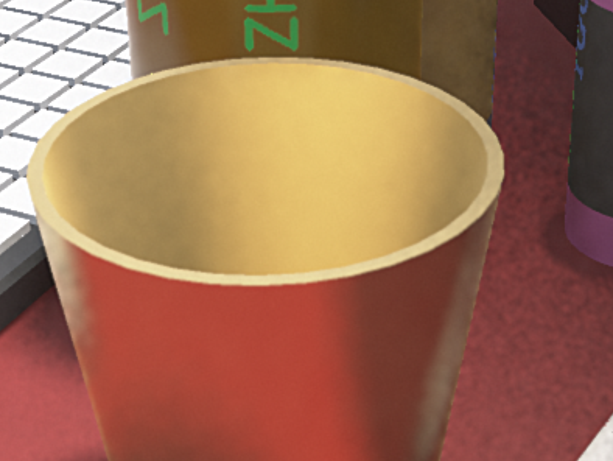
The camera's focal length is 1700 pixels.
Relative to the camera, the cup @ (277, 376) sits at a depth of 30 centimetres.
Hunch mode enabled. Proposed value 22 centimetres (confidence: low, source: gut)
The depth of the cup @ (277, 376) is 30 centimetres.
